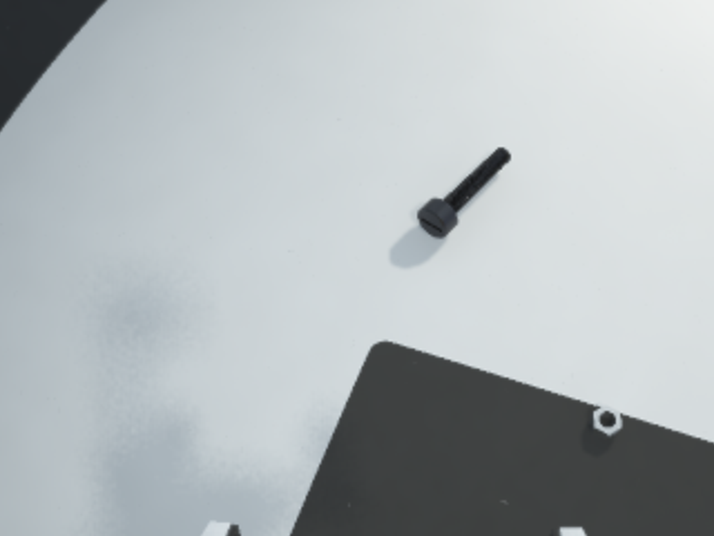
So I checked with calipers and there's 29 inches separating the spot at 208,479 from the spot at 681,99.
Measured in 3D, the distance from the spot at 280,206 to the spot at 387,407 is 10 inches.
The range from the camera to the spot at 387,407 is 21 inches.
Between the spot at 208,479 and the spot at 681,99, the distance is 29 inches.
